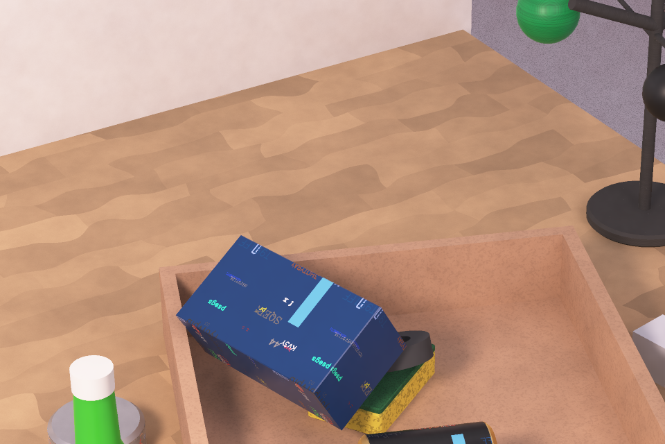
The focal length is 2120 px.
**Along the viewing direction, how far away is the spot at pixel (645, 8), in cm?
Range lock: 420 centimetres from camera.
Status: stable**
420 centimetres

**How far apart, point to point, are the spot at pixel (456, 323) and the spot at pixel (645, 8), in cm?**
229 centimetres

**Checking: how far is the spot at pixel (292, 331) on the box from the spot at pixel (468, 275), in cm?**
27 centimetres

